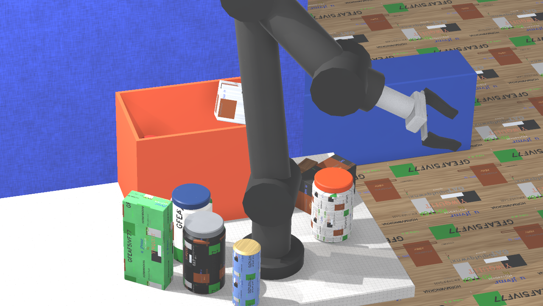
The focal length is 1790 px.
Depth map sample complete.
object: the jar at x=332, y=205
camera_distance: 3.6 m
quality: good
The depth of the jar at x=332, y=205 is 3.6 m.
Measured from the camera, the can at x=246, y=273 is 3.41 m away.
